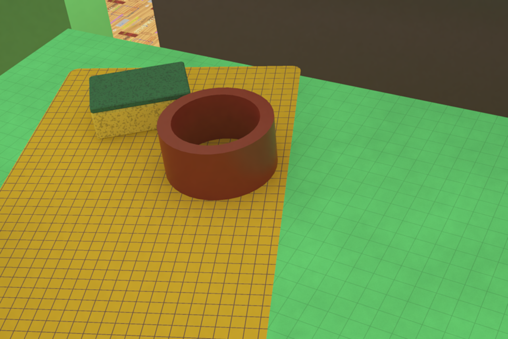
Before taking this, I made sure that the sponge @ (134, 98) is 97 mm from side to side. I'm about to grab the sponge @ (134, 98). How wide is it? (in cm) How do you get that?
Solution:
Physical size ≈ 9.7 cm (as stated)
Answer: 9.7 cm
